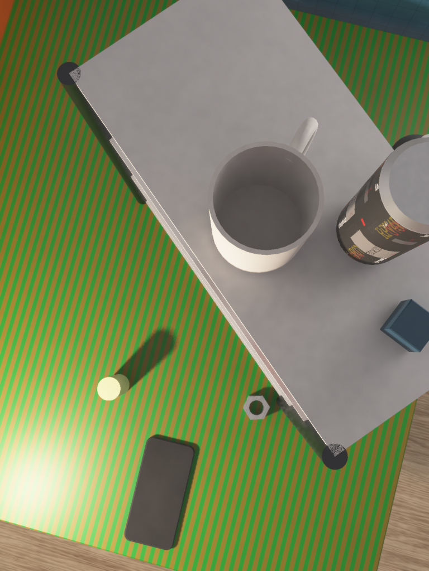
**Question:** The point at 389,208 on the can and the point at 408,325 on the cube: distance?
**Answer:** Around 5 inches.

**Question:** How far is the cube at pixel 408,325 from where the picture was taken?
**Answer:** It's 16.1 inches away.

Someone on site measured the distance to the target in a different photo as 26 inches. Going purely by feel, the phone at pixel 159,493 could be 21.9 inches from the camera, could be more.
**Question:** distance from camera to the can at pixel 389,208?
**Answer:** Roughly 12.2 inches from the viewpoint.

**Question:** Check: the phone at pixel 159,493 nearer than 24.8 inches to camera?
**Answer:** no

